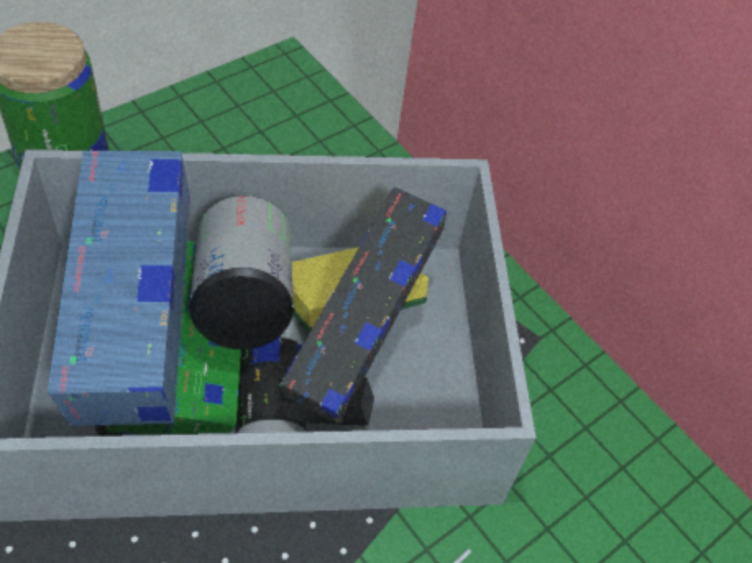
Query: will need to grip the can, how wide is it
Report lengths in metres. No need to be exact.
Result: 0.07 m
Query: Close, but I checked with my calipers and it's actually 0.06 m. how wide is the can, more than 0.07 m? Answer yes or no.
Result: No
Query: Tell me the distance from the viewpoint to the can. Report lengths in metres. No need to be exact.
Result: 0.55 m
